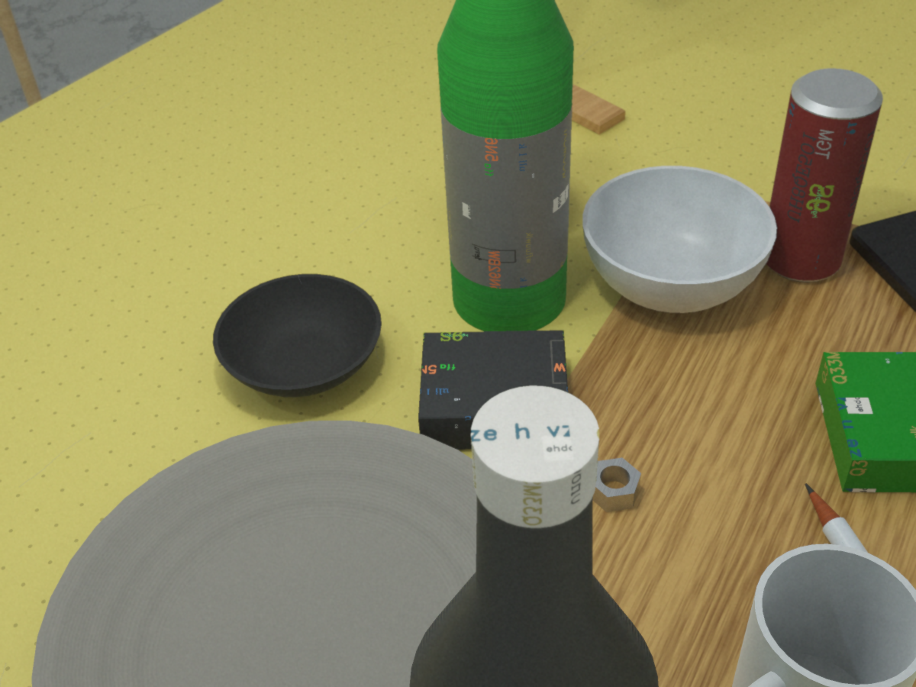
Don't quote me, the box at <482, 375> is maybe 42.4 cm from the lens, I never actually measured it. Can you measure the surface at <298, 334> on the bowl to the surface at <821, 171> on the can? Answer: roughly 34.2 cm
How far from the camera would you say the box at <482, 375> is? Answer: Approximately 65.8 cm.
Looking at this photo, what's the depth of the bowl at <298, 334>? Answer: It's 72.8 cm away.
